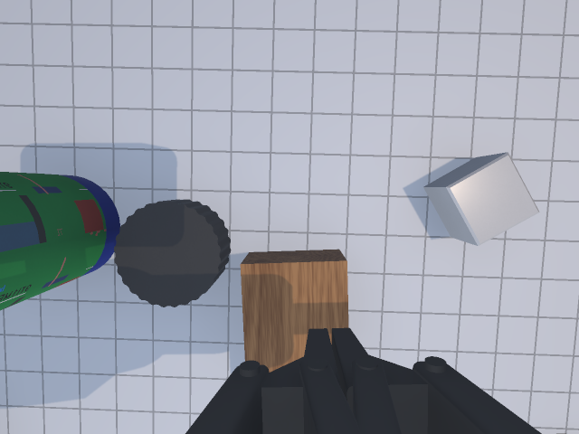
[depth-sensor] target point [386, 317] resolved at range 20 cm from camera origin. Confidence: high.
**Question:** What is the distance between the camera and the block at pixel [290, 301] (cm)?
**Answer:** ~16.9 cm.

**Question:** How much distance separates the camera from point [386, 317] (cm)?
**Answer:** 20 cm.

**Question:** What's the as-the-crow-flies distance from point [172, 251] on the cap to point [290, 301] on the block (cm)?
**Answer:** ~6.2 cm.

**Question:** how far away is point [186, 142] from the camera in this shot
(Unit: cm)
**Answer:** ~19.4 cm.

